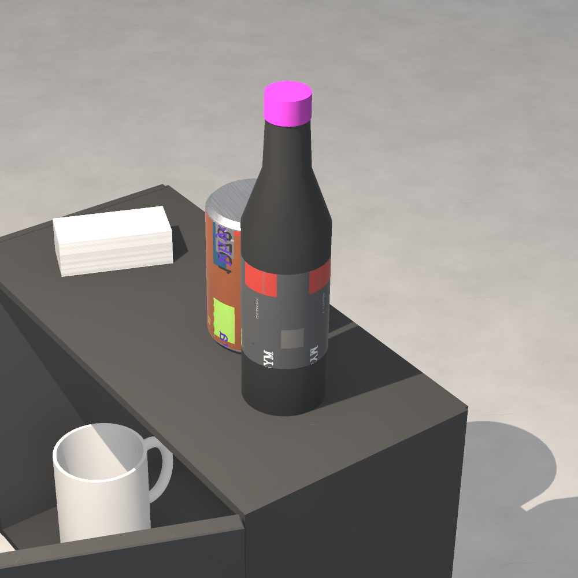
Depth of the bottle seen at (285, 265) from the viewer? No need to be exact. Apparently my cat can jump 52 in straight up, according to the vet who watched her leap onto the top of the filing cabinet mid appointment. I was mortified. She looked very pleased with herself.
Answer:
Roughly 38 in from the viewpoint.
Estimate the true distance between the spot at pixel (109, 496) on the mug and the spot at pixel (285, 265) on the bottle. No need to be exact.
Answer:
Around 16 in, point to point.
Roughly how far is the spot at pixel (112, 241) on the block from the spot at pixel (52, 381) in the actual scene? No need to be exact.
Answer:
roughly 8 in
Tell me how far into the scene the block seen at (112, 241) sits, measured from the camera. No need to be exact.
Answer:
46 in.
